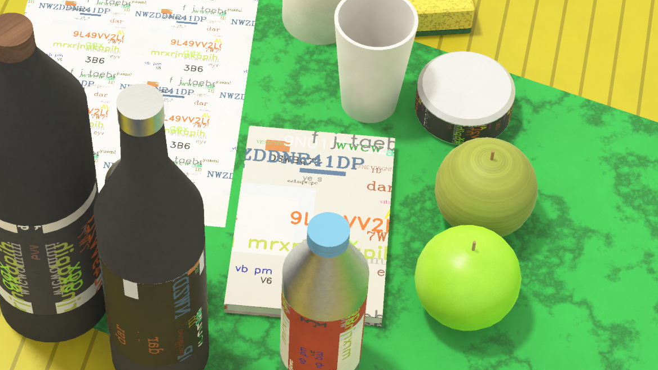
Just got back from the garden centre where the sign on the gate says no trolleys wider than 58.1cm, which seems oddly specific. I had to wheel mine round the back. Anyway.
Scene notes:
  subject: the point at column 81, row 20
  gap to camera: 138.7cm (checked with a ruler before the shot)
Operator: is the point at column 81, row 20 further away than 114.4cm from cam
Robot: yes
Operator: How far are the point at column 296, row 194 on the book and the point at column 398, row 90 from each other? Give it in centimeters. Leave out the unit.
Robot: 12.5
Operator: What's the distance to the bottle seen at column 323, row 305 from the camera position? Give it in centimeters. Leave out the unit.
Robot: 108.5
